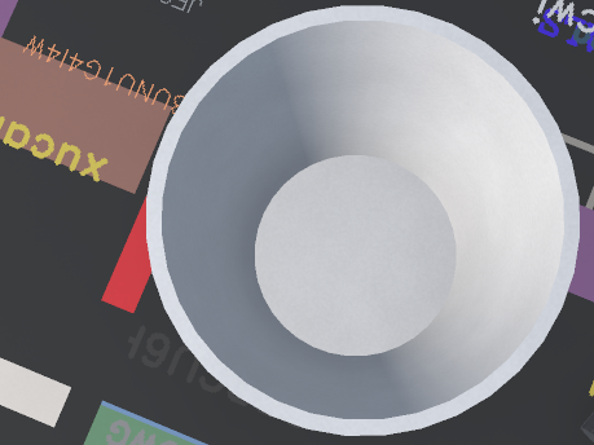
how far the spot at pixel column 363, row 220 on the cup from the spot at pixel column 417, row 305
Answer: approximately 0.026 m
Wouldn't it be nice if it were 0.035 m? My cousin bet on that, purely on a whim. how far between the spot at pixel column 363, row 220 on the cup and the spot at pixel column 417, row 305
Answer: approximately 0.026 m
